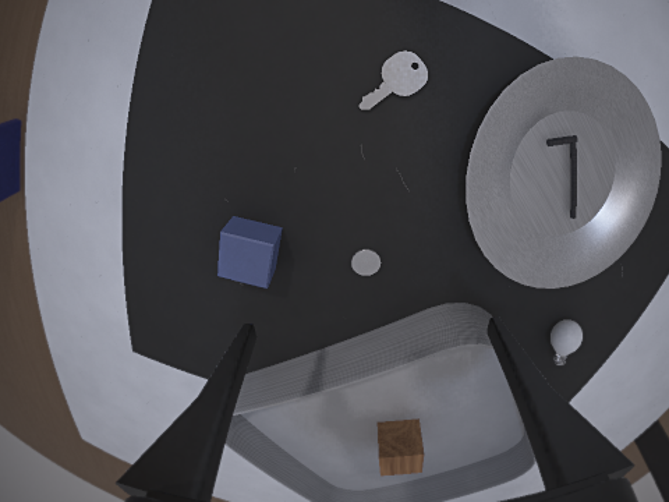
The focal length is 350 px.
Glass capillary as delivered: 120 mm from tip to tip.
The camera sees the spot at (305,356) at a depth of 257 mm.
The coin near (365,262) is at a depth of 214 mm.
